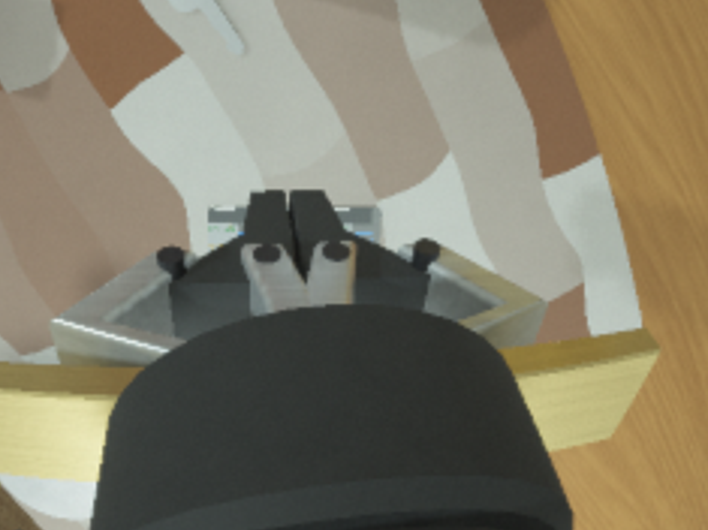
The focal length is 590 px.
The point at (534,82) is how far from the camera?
~0.28 m

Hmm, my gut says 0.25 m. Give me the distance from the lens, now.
~0.28 m

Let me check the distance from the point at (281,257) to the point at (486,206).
~0.23 m

